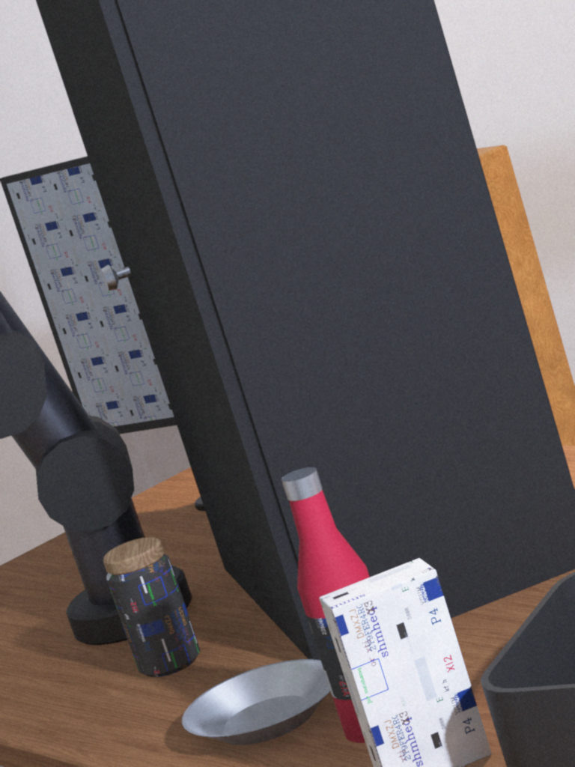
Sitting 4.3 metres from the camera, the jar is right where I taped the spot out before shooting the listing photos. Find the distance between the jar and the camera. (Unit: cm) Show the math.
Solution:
Distance ≈ 430.0 cm (from the question)
No estimate is needed, so the answer is 430.0 cm.
